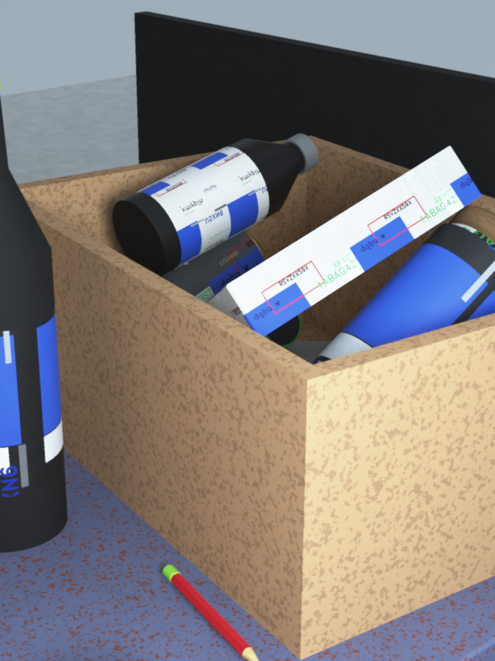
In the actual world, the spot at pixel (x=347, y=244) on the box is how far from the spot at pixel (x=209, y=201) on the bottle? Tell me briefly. About 0.194 metres.
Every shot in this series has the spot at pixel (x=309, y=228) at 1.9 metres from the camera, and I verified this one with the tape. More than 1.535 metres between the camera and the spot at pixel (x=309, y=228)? Yes
